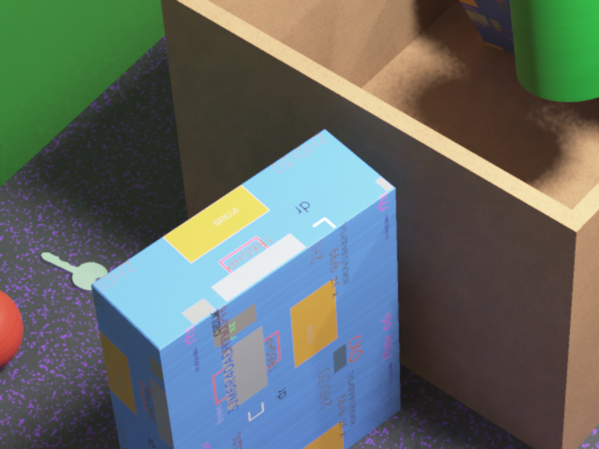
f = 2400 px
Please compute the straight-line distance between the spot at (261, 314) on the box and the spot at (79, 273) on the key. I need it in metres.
0.28 m
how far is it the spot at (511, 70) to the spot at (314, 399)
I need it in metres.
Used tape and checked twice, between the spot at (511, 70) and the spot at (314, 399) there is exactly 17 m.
About 0.36 m, going by the photo. Is 17 m a typo?
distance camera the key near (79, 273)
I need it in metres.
1.55 m
